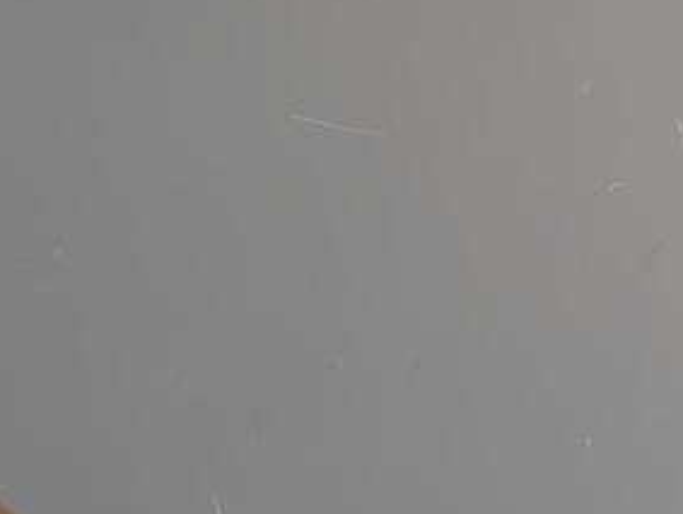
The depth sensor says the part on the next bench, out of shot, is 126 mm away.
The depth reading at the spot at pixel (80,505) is 441 mm.
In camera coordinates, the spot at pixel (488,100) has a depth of 336 mm.
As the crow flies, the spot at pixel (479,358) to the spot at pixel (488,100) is 92 mm.
